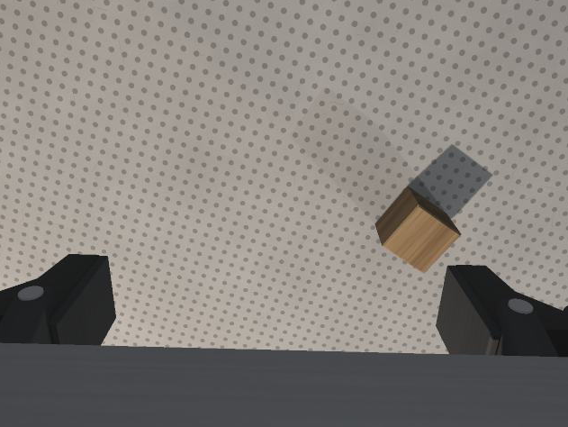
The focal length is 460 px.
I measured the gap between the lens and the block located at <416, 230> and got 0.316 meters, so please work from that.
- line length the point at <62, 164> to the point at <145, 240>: 0.084 meters
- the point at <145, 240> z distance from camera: 0.372 meters
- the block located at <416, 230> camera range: 0.316 meters
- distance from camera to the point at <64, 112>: 0.333 meters
